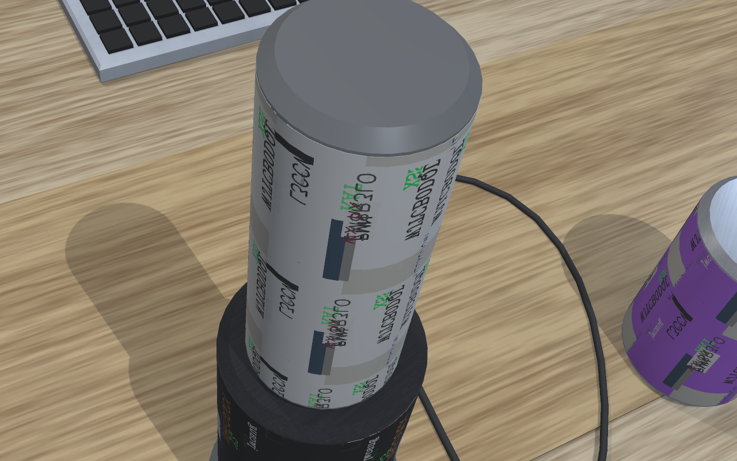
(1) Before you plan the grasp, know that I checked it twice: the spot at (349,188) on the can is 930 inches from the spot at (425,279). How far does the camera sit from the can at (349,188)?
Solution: 8.2 inches
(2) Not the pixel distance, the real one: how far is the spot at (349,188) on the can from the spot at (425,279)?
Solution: I think there's been a mix-up: it looks like 12.3 inches, not 930 inches.
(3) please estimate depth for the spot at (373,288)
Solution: 9.6 inches
